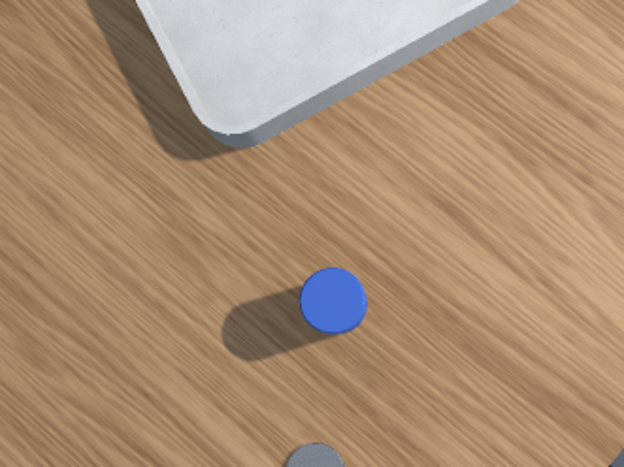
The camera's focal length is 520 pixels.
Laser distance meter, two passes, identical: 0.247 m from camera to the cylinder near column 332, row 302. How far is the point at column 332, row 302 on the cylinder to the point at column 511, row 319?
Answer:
0.1 m.
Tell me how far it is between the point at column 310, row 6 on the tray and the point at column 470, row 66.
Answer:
0.099 m.
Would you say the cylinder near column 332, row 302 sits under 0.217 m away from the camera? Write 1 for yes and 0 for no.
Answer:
0
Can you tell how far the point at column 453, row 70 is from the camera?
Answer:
0.299 m.
